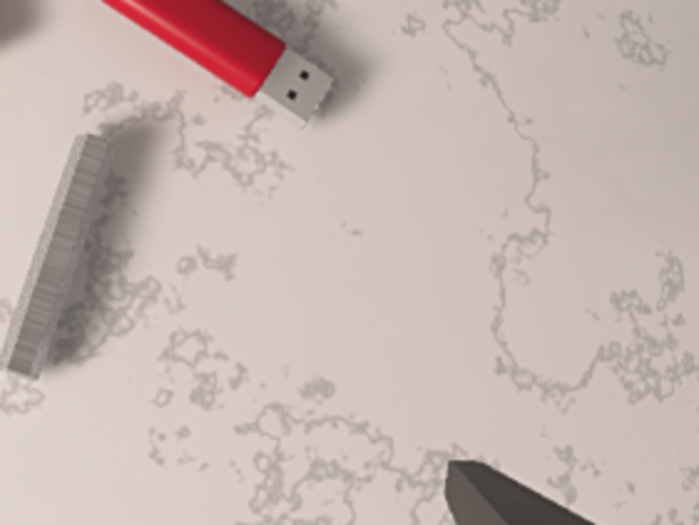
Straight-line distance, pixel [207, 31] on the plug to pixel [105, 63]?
about 0.9 in
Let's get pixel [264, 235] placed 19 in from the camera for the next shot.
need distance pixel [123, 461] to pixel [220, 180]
about 2.3 in
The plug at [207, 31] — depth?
about 7.8 in
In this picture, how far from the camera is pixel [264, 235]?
about 8 in
